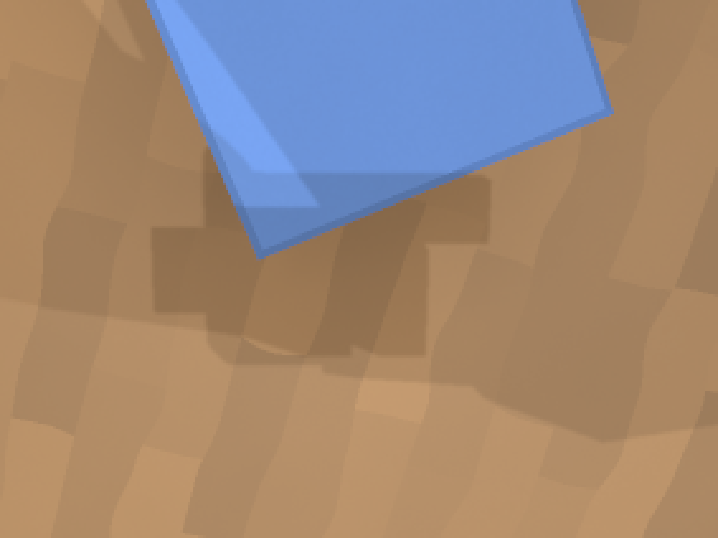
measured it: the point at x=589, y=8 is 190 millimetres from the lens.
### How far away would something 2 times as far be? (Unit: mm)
380 millimetres

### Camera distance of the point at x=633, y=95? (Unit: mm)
roughly 193 millimetres

